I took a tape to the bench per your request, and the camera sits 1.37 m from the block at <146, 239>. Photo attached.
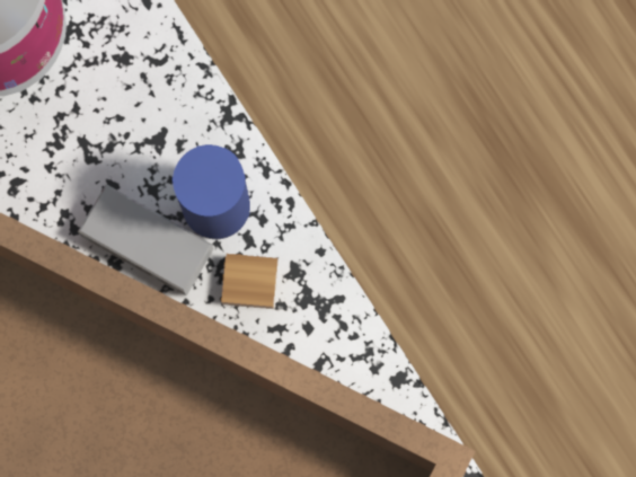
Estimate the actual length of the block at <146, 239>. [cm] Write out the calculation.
Distance ≈ 137.0 cm (from the question)
Edge pixels: (92, 209), (199, 270)
Size in the image = √((199 - 92)² + (270 - 209)²) = 123 px
Focal length ≈ 3110 px
Physical size = distance × size in the image / focal length = 137.0 × 123 / 3110 = 5.4 cm
